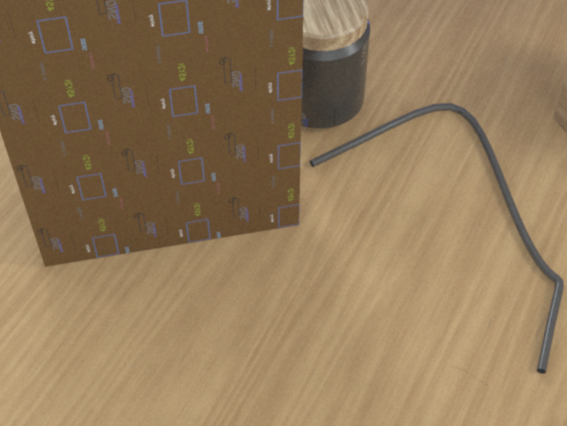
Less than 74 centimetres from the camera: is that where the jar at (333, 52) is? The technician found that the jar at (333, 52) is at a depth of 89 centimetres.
No.
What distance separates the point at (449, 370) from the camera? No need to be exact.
That's 81 centimetres.
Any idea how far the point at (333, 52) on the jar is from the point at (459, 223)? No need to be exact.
It comes to 19 centimetres.
